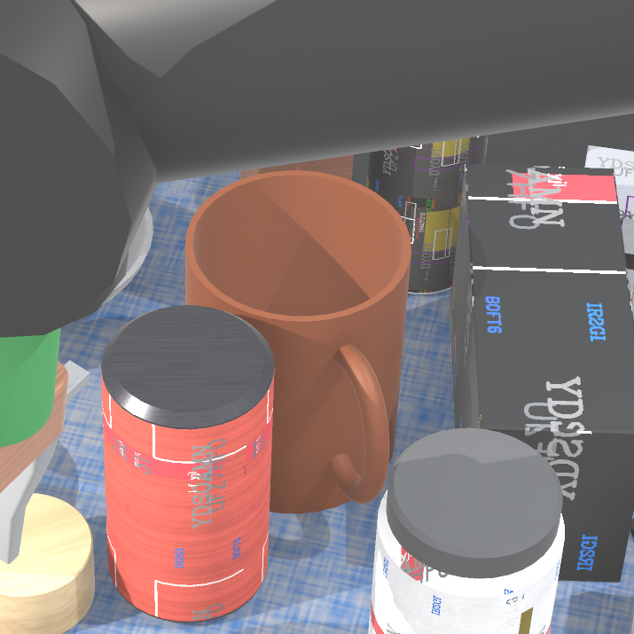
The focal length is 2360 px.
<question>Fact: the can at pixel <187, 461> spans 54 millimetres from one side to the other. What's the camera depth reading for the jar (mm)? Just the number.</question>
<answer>700</answer>
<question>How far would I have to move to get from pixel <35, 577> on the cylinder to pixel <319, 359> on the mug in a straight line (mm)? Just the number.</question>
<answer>119</answer>
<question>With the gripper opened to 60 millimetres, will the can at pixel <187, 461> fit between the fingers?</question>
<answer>Yep.</answer>
